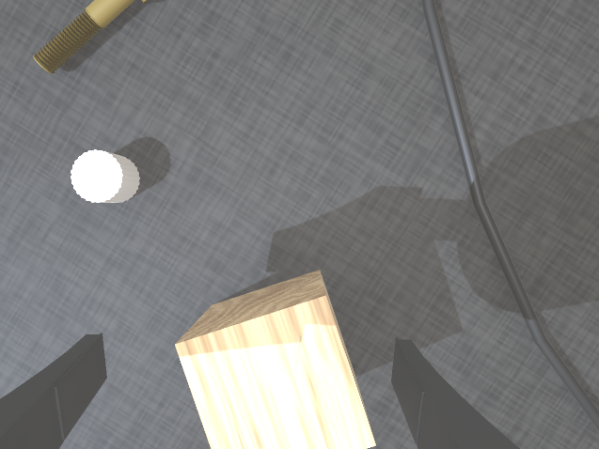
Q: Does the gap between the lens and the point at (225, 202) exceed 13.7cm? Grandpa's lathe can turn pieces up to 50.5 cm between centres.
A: Yes.
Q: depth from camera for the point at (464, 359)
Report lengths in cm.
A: 18.5
